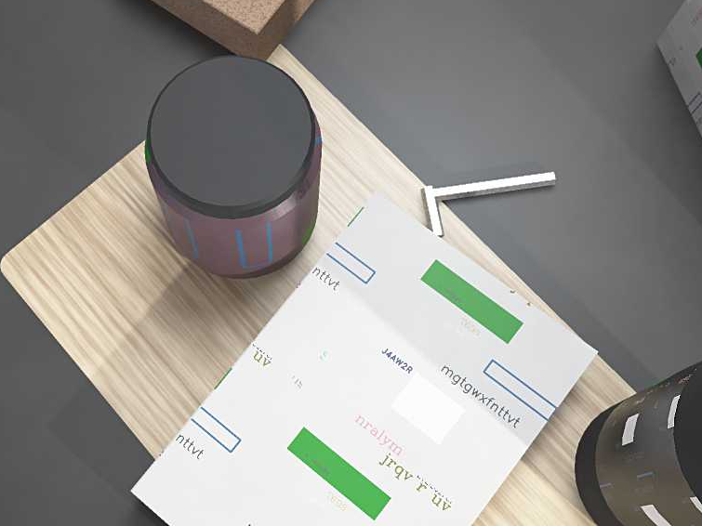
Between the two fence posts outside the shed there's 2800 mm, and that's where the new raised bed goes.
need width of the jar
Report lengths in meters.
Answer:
About 0.08 meters.
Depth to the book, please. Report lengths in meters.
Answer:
0.528 meters.
